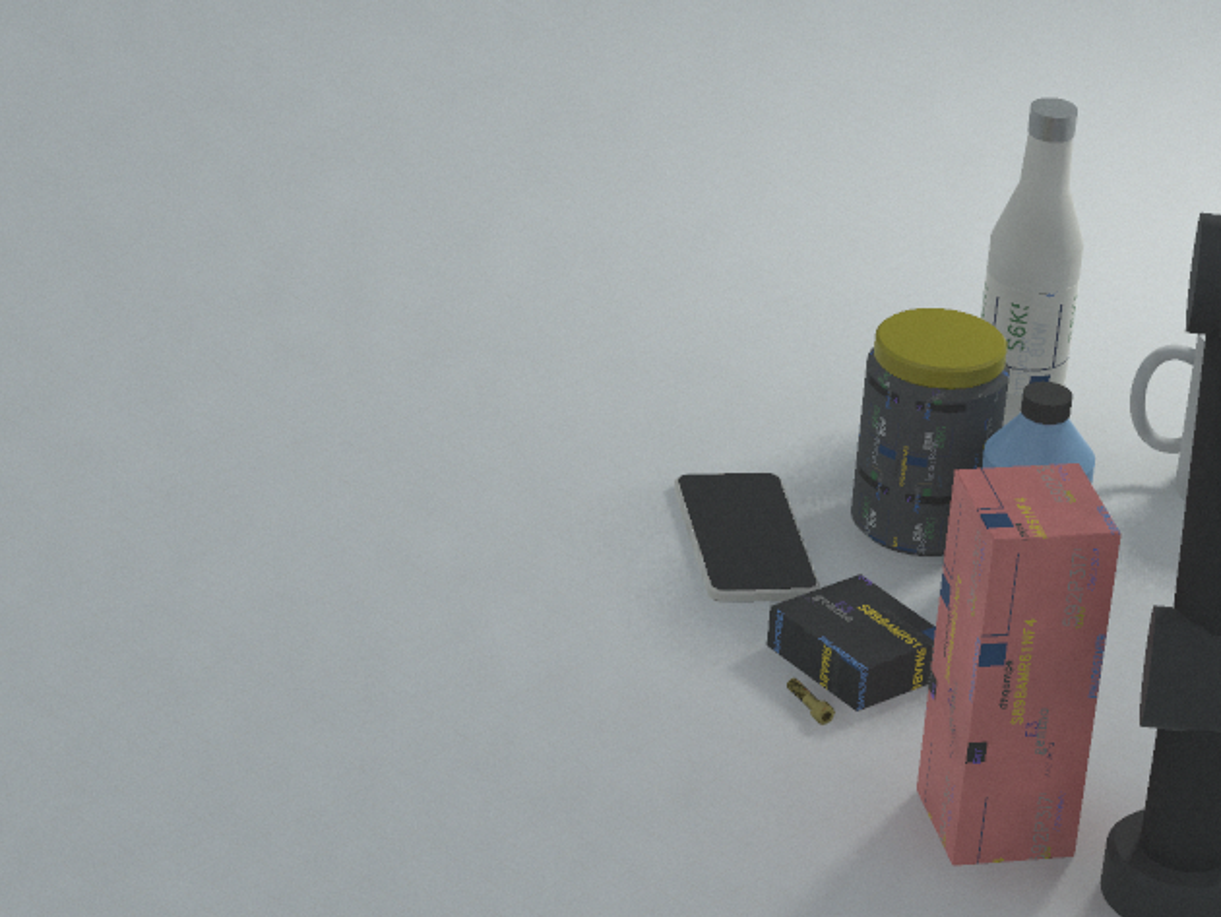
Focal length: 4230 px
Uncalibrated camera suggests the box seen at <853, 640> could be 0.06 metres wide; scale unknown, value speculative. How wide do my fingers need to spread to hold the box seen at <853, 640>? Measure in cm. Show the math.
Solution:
Depth ≈ 251.1 cm
Edge pixels: (799, 598), (919, 686)
Span in the image = √((919 − 799)² + (686 − 598)²) = 149 px
True span = depth × span in the image / focal length = 251.1 × 149 / 4230 = 8.8 cm
